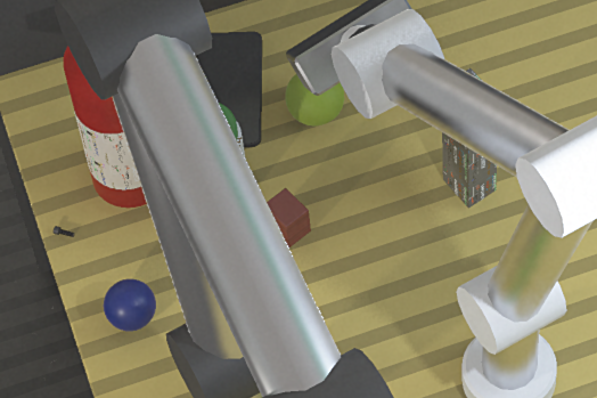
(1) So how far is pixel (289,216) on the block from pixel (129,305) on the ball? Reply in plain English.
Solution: Straight-line distance, pixel (289,216) on the block to pixel (129,305) on the ball: 0.2 meters.
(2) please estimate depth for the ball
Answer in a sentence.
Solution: Relative to the camera, the ball sits at a depth of 2.55 meters.
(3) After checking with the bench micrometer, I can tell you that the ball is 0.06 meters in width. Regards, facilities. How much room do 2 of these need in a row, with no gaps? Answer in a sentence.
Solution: That comes to 0.12 meters.
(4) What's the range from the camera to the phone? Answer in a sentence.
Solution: The range from the camera to the phone is 3.04 meters.
